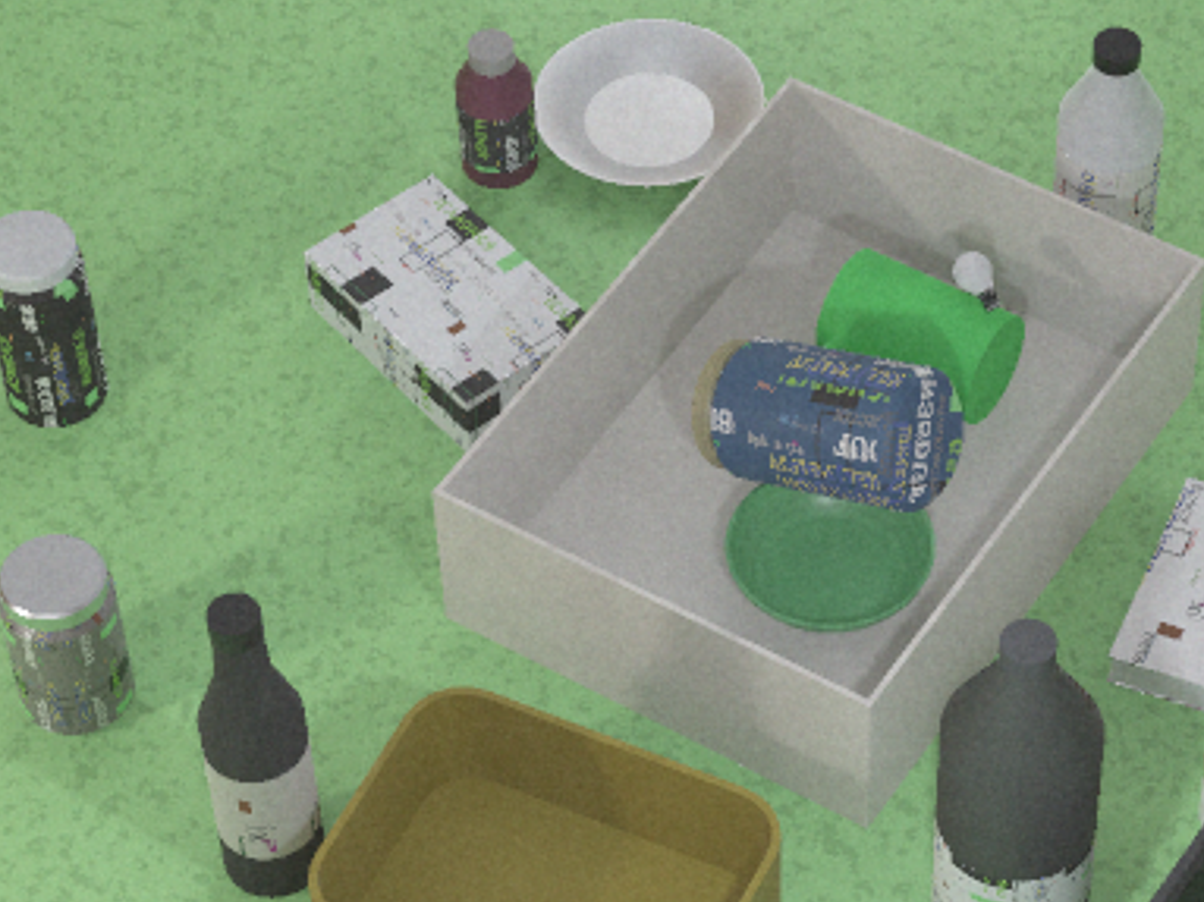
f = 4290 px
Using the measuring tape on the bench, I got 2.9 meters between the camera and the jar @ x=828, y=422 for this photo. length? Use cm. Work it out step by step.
Depth = 290.0 cm, as given
Endpoints: (696, 395), (961, 448)
Apparent size = √((961 - 696)² + (448 - 395)²) = 270 px
Physical size = depth × apparent size / focal length = 290.0 × 270 / 4290 = 18.3 cm
